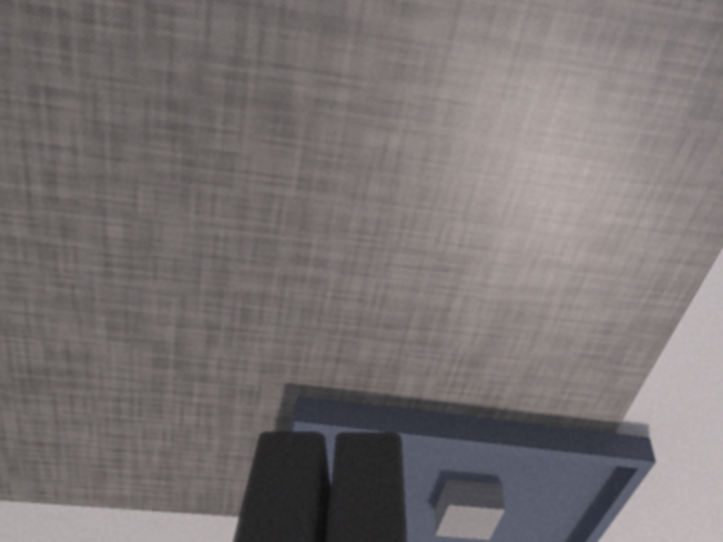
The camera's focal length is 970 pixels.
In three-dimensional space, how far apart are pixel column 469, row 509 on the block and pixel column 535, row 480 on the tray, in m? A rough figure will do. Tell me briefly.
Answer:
Approximately 0.03 m.
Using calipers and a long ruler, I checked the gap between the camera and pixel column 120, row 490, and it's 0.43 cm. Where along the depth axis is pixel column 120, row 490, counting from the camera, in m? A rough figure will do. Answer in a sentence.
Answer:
0.43 cm can't be right. It looks like about 0.43 m.
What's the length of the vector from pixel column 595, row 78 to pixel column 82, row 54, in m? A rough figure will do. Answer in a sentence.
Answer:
The distance is about 0.14 m.
